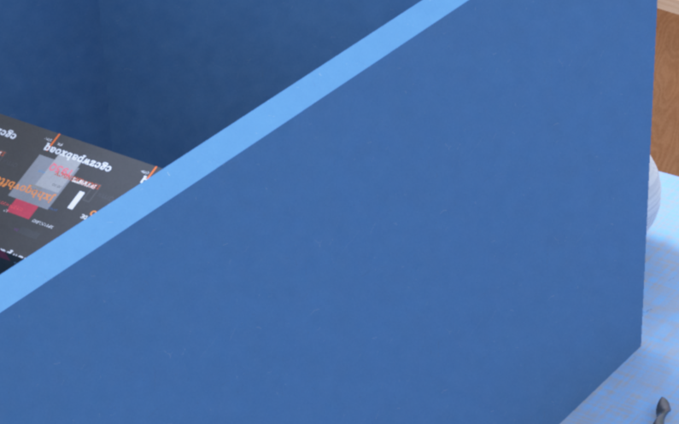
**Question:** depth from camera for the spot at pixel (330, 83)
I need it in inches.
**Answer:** approx. 28.7in

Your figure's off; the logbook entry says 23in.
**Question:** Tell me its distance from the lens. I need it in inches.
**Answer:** 23in

